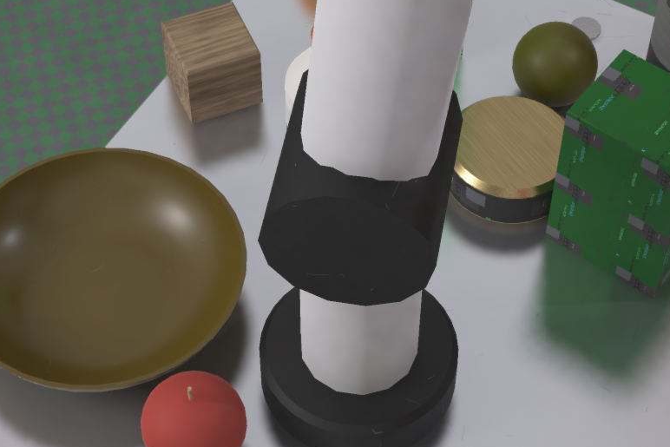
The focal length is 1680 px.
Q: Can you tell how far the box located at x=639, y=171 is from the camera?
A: About 38.1 in.
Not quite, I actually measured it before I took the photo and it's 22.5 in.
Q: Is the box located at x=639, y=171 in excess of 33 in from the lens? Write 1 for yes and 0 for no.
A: 0
